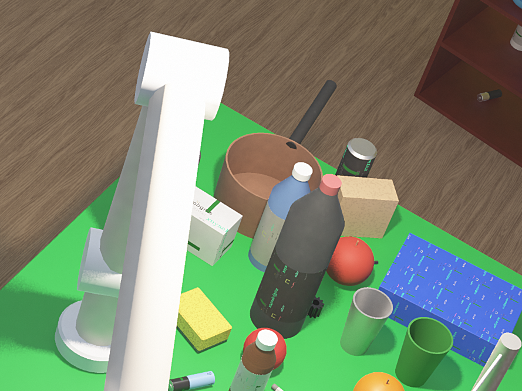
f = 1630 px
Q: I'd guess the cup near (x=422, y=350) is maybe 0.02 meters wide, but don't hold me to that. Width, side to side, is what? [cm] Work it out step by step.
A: Depth ≈ 255.0 cm
Opposite edges: (404, 339), (437, 364)
Span in the image = sqrt((437 - 404)^2 + (364 - 339)^2) = 41 px
Physical span = depth * span in the image / focal length = 255.0 * 41 / 1630 = 6.4 cm
